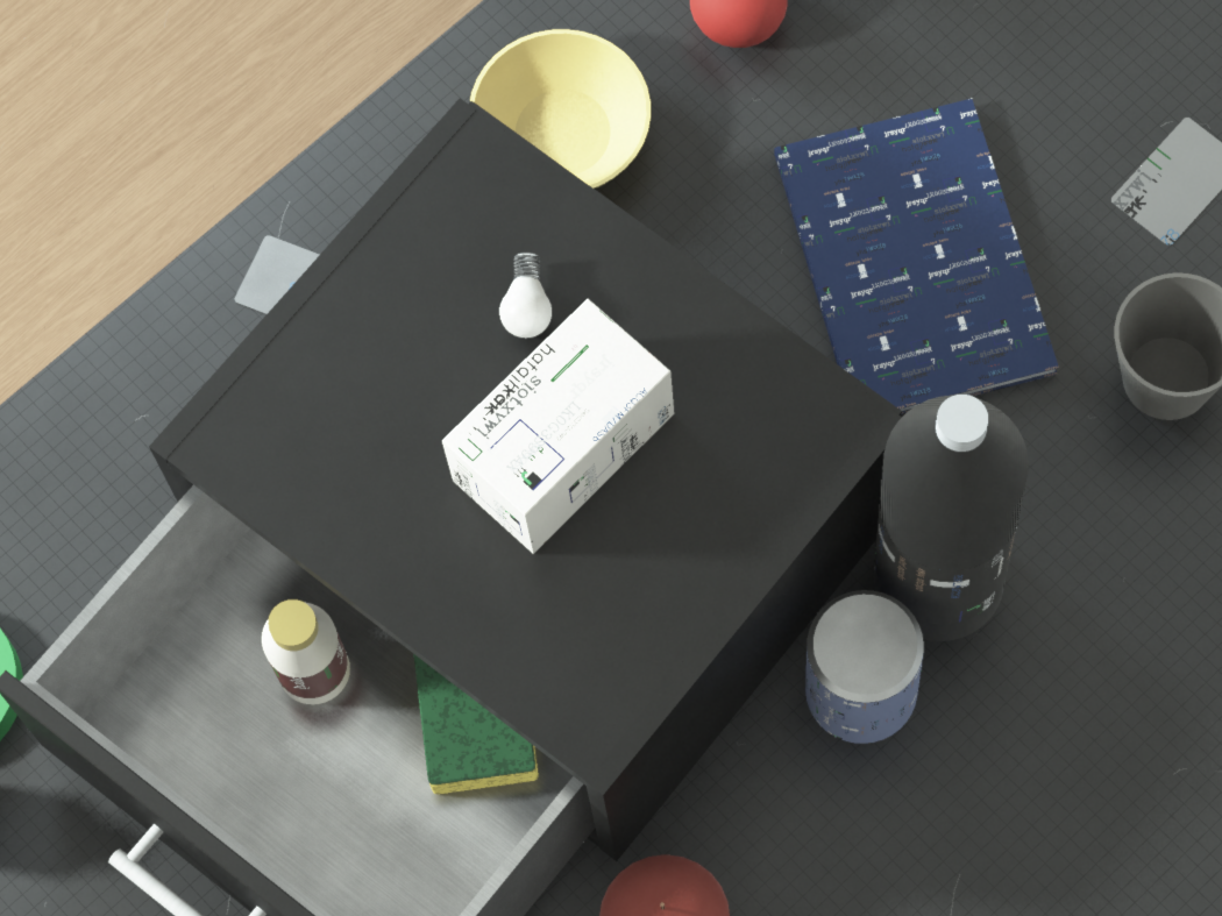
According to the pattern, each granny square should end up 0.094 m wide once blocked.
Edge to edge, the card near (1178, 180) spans 0.05 m.
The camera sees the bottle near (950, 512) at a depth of 2.03 m.
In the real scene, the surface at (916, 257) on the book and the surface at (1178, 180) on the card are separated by 0.2 m, point to point.
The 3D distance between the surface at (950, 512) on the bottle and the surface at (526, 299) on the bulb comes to 0.3 m.
